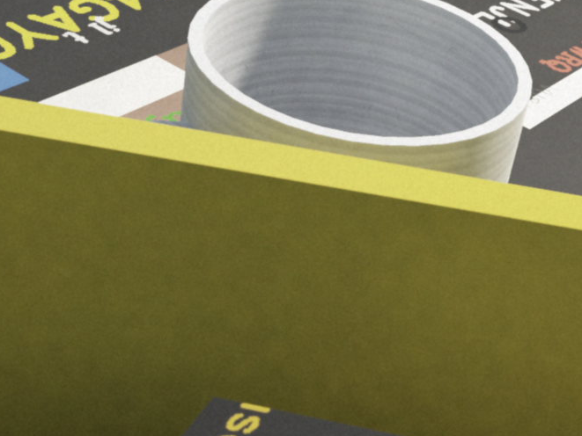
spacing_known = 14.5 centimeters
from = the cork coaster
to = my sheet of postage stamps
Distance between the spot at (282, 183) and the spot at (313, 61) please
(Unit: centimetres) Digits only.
12.3
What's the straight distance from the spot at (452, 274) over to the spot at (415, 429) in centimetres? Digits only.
3.7
